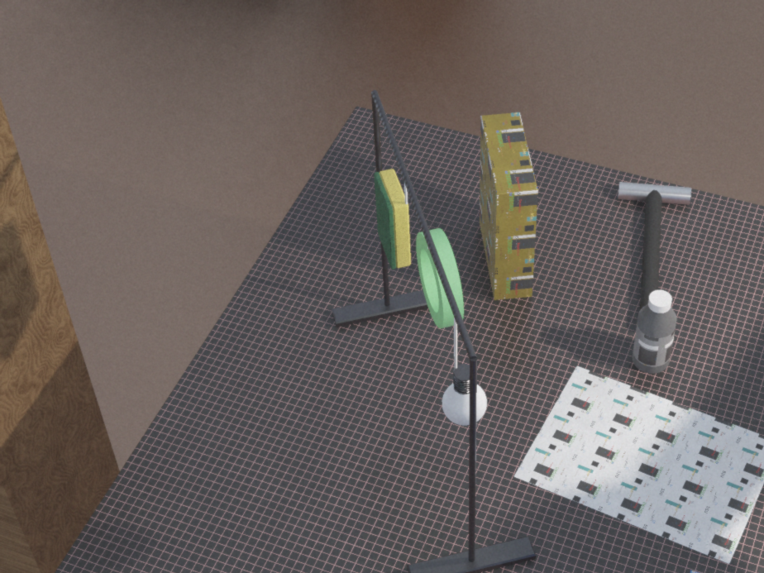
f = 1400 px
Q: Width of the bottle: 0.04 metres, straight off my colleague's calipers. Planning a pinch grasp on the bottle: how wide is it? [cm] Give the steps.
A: Actual span = 4.0 cm, as given
No estimate is needed, so the answer is 4.0 cm.
